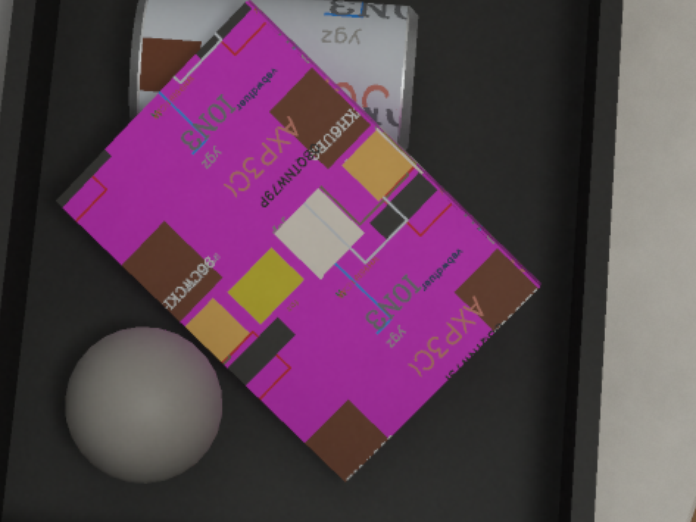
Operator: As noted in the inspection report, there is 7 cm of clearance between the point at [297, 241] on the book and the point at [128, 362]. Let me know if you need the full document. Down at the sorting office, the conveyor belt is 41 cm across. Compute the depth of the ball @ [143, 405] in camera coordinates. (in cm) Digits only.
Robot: 84
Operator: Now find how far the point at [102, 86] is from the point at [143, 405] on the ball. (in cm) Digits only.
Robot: 14
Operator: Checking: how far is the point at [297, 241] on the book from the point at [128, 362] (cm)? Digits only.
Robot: 7
